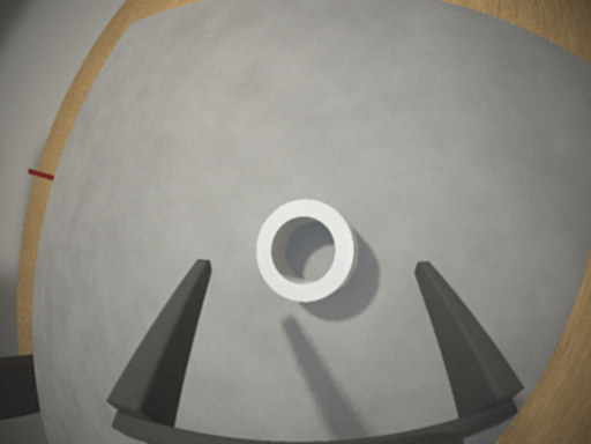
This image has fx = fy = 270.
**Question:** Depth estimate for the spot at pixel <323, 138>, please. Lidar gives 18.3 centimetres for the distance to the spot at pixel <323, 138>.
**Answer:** 18.3 centimetres

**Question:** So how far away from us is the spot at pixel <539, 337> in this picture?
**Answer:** 11 centimetres

